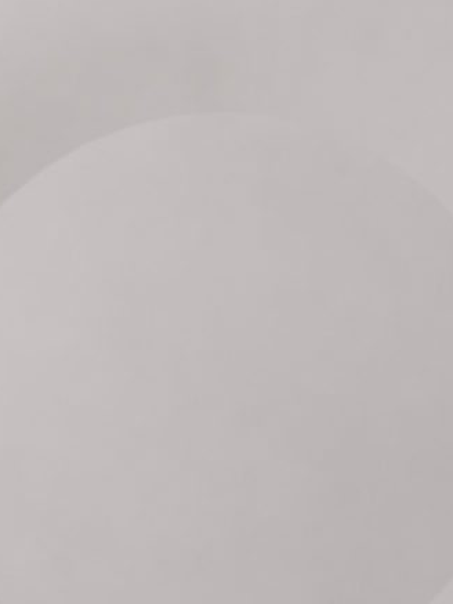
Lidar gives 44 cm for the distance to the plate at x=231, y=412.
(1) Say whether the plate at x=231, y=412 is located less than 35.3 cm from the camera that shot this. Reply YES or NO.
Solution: NO.
